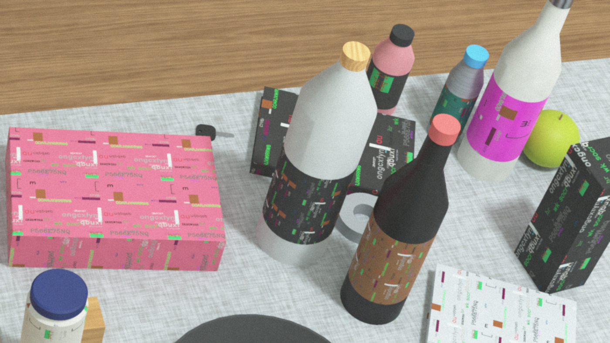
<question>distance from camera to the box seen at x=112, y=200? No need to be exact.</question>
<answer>1.7 metres</answer>
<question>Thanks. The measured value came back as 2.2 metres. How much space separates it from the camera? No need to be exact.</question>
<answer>2.2 metres</answer>
